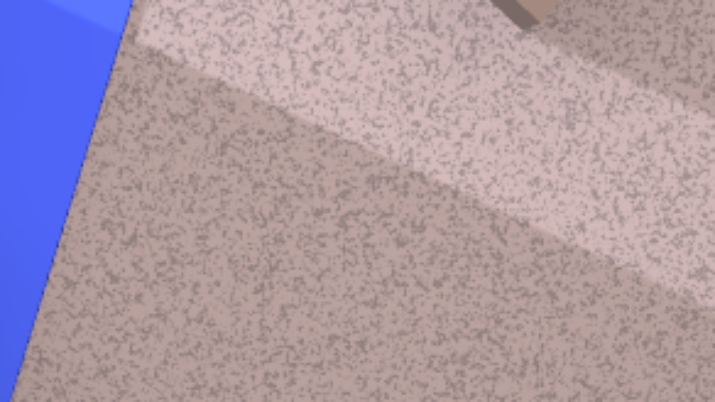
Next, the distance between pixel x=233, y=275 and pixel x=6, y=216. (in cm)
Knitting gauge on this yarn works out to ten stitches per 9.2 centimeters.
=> 5.6
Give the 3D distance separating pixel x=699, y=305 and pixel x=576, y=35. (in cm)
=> 7.2
